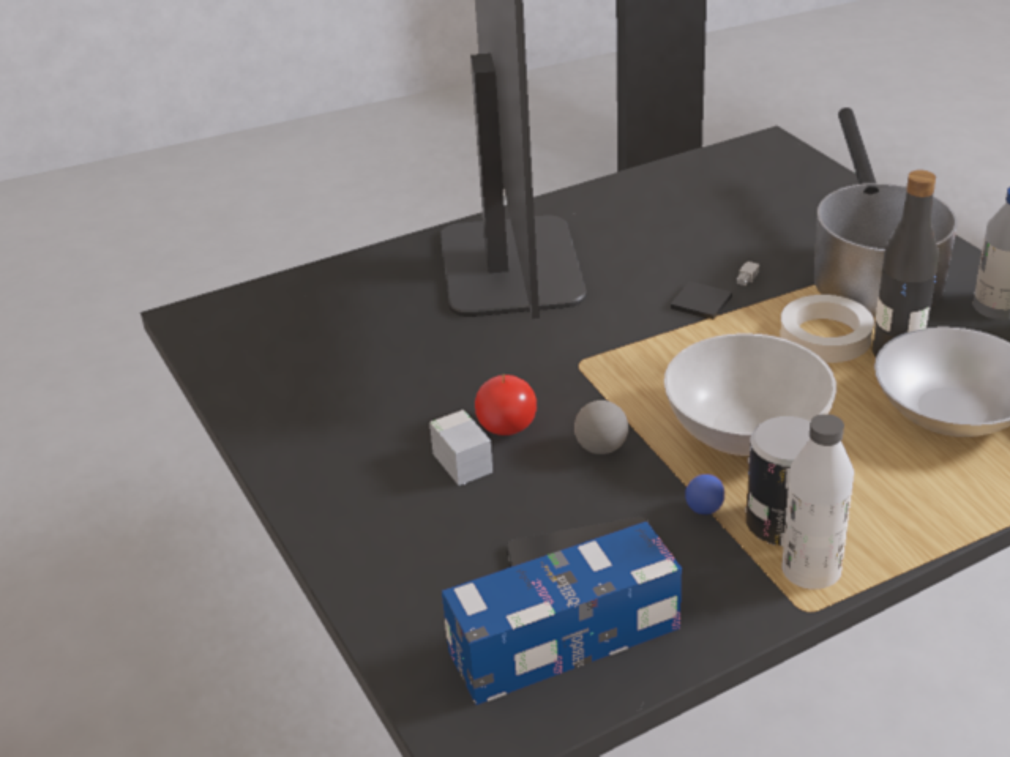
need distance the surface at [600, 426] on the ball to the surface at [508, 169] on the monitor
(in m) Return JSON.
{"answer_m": 0.33}
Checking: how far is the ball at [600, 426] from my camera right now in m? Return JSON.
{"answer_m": 1.39}
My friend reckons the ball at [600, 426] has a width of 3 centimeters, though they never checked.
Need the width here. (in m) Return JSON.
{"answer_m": 0.05}
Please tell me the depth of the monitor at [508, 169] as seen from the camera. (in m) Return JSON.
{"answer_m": 1.53}
